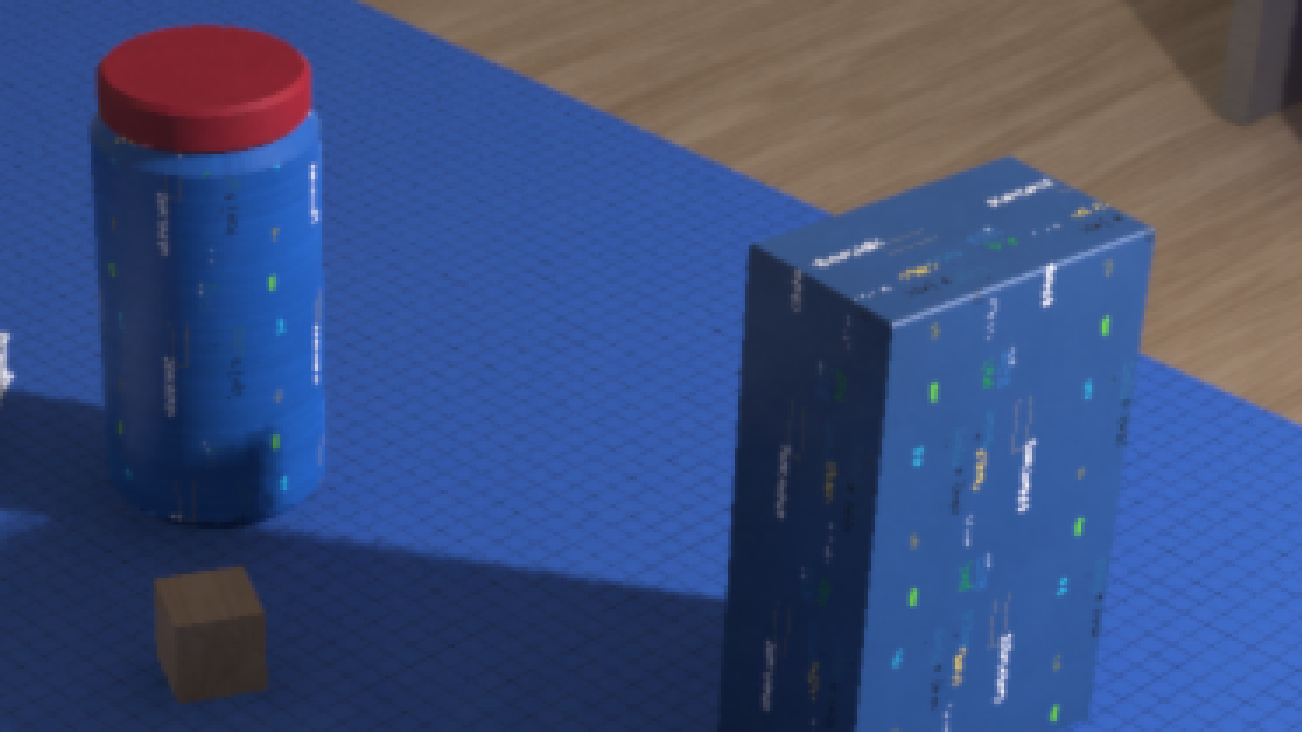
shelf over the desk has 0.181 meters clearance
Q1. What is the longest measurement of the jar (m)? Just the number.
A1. 0.155

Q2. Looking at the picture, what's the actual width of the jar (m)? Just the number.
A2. 0.068

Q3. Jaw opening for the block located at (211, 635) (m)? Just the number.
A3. 0.031

